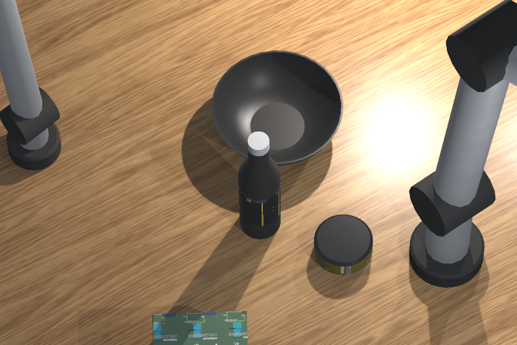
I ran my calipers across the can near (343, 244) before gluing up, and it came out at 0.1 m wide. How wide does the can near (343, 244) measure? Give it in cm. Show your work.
Actual size = 10.0 cm (given)
There's nothing to calculate: the width is 10.0 cm.
